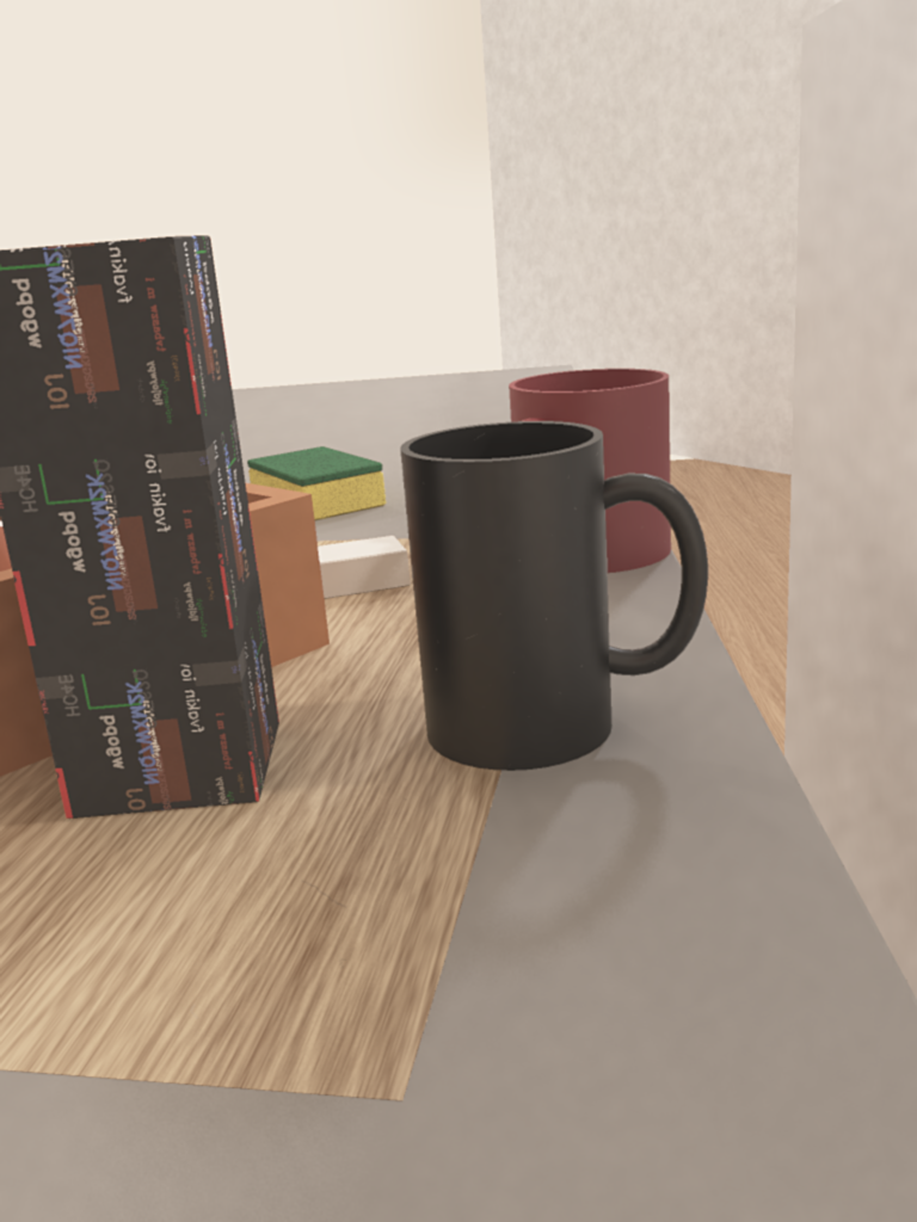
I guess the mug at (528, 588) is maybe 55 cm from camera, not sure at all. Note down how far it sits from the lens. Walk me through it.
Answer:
Physical size: about 10.6 cm
Opposite edges: (414, 605), (707, 578)
Apparent size = sqrt((707 - 414)^2 + (605 - 578)^2) = 294 px
Focal length: about 1100 px
Depth = focal length * physical size / apparent size = 1100 * 10.6 / 294 = 39.7 cm
